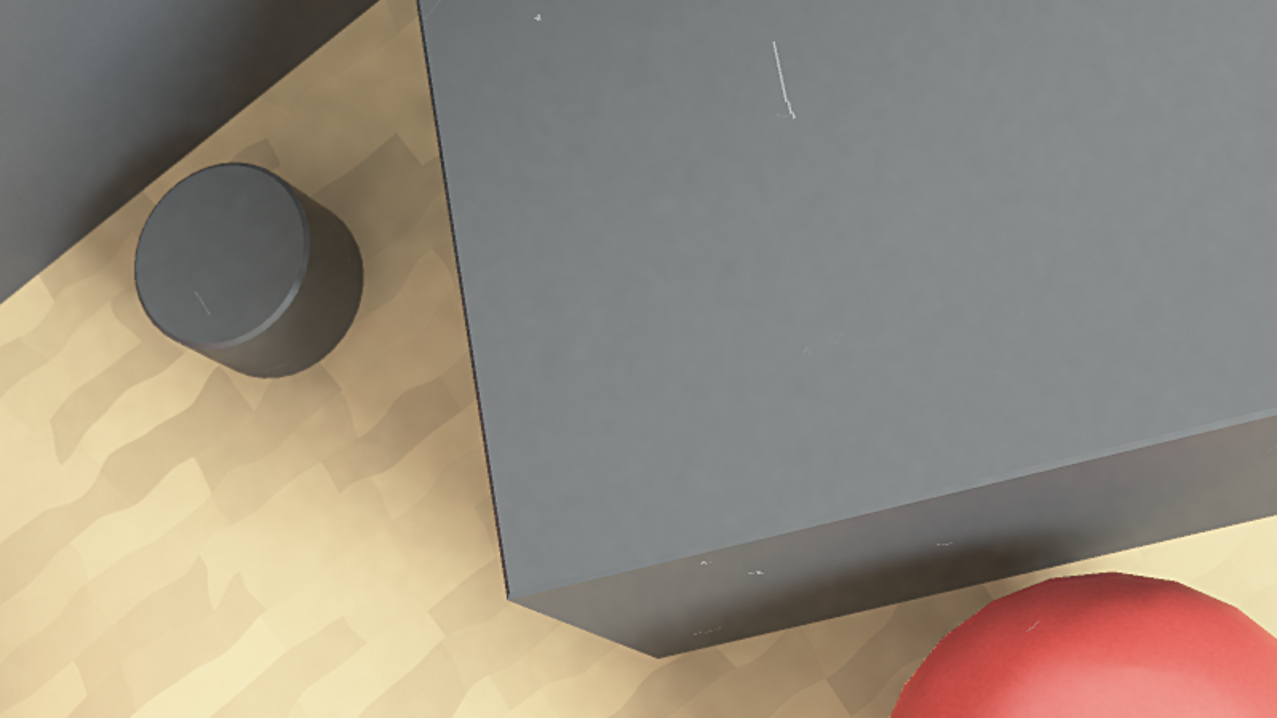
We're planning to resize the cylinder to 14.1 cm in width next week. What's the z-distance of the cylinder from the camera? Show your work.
Actual size ≈ 4.0 cm
Edge pixels: (147, 218), (352, 320)
Size in pixels = √((352 − 147)² + (320 − 218)²) = 229 px
Focal length ≈ 2430 px
Depth = focal length × actual size / size in pixels = 2430 × 4.0 / 229 = 42.4 cm
